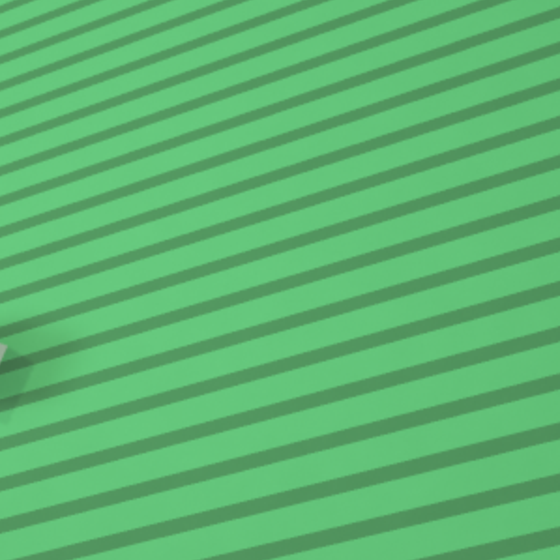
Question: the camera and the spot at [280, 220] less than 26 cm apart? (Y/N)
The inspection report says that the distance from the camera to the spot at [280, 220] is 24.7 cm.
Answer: Y

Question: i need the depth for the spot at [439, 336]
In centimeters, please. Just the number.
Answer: 22.6

